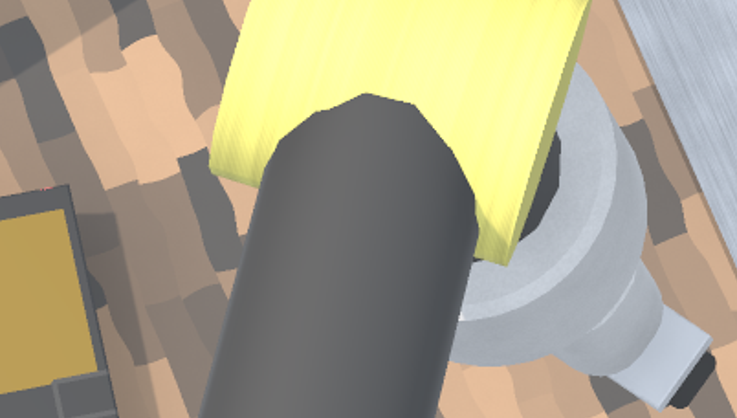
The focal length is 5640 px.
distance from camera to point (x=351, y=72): 122 cm
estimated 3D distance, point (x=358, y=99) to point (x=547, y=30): 4.4 cm
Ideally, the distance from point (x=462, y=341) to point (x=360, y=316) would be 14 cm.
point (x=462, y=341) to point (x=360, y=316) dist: 14.3 cm
